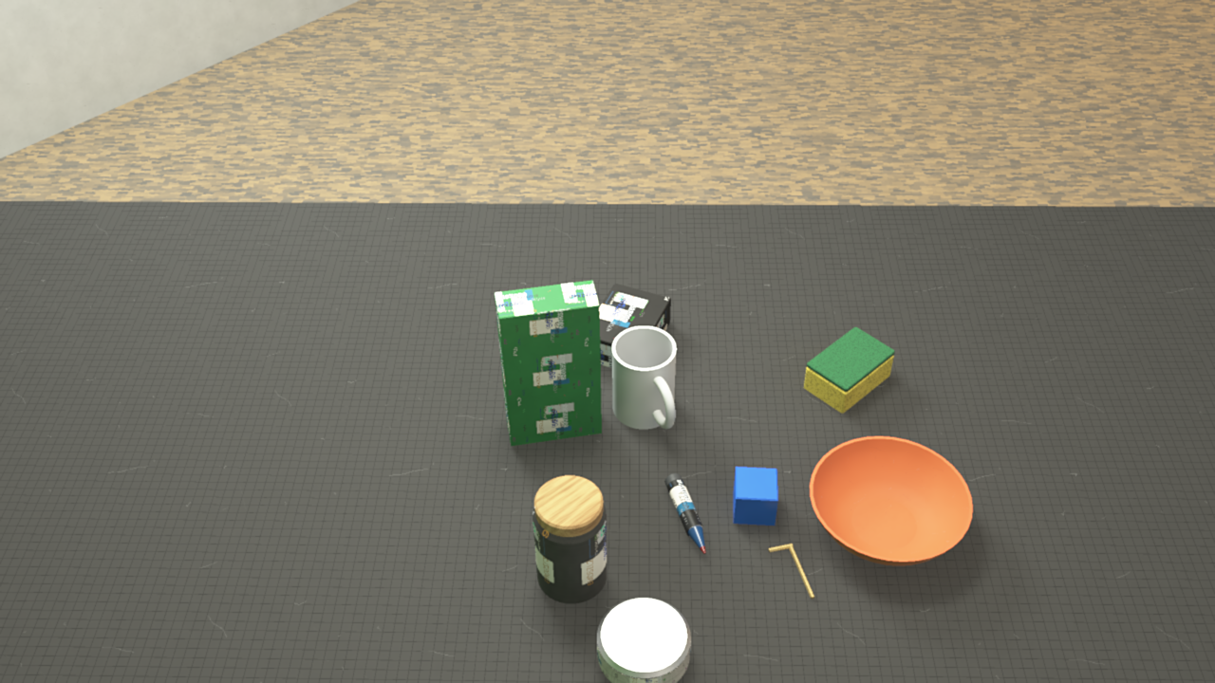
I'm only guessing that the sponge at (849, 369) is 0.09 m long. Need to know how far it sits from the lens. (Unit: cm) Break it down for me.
Real size: about 9.7 cm
Edges: (815, 396), (882, 342)
Size in the image = sqrt((882 - 815)^2 + (396 - 342)^2) = 86 px
Focal length: about 1250 px
Depth = focal length * real size / size in the image = 1250 * 9.7 / 86 = 141.0 cm
